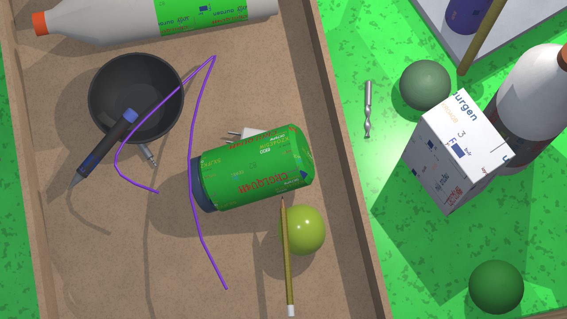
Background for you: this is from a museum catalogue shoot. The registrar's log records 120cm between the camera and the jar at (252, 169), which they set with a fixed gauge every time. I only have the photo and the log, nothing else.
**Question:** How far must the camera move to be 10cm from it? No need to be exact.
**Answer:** 110cm.

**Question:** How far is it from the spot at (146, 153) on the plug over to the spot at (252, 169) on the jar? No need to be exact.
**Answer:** 17cm.

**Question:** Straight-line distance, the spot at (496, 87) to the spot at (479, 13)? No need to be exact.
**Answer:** 12cm.

